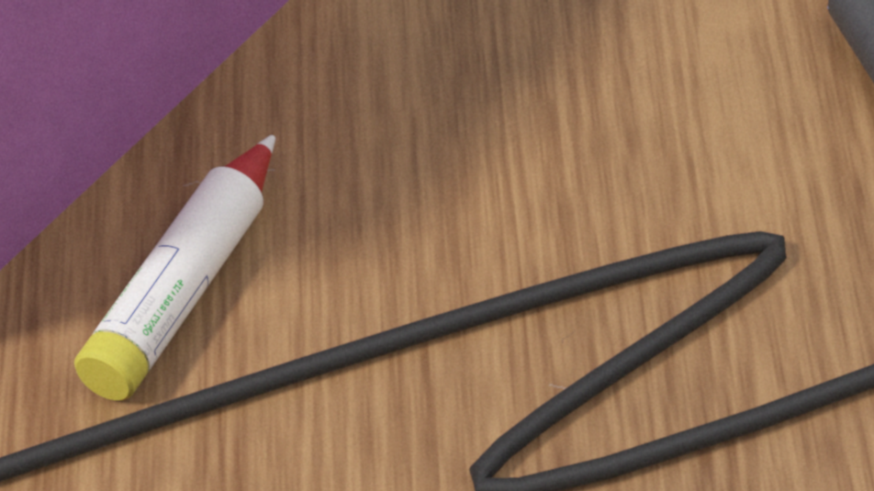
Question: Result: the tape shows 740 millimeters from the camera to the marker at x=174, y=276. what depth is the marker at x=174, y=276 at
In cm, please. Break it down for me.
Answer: Distance from the camera ≈ 74.0 cm (as stated)
There's nothing to calculate: the depth is 74.0 cm.
